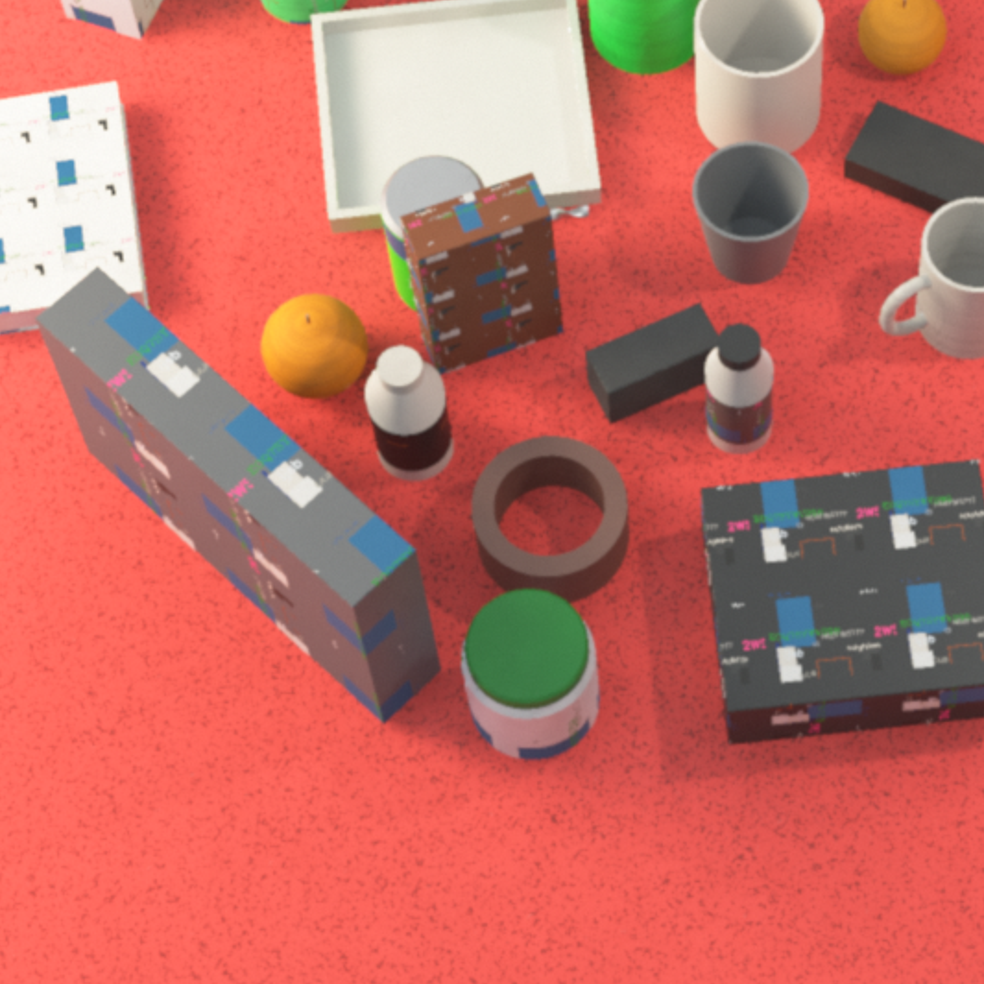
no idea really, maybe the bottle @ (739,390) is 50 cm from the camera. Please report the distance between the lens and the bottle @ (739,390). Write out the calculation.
Real size: about 4.5 cm
Edge pixels: (706, 388), (772, 388)
Size in the image = 772 - 706 = 66 px
Focal length: about 3220 px
Distance = focal length * real size / size in the image = 3220 * 4.5 / 66 = 219.5 cm
